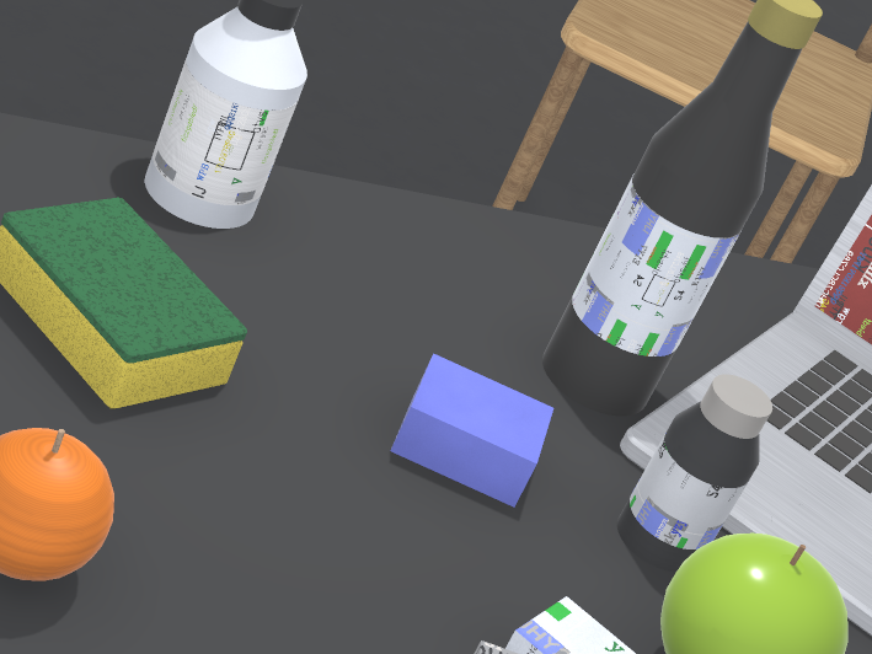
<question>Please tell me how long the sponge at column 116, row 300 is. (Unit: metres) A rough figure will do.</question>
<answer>0.12 metres</answer>
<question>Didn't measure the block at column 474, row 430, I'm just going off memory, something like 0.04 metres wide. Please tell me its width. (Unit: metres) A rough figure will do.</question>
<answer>0.06 metres</answer>
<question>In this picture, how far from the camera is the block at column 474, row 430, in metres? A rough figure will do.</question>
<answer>0.94 metres</answer>
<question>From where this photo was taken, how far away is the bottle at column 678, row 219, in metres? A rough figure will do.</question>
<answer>0.98 metres</answer>
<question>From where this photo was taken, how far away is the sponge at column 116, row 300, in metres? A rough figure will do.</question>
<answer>0.91 metres</answer>
